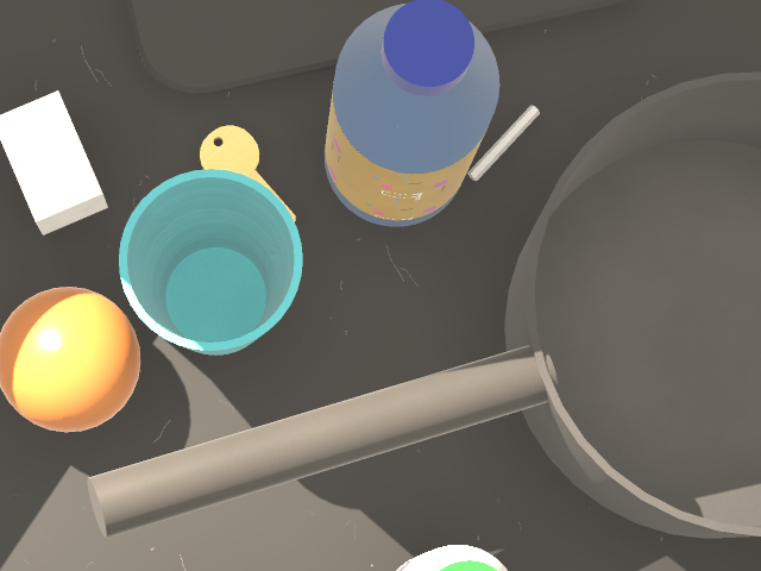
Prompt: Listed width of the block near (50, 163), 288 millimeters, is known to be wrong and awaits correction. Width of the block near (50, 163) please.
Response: 28 millimeters

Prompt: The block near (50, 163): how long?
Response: 50 millimeters

